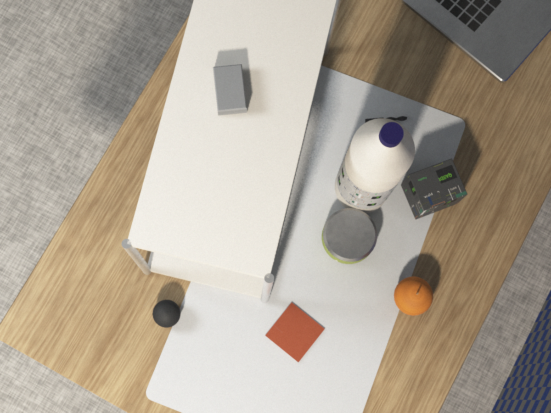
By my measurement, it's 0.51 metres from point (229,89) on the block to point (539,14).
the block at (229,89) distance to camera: 1 metre
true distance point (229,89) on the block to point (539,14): 0.51 metres
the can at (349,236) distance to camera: 1.18 metres
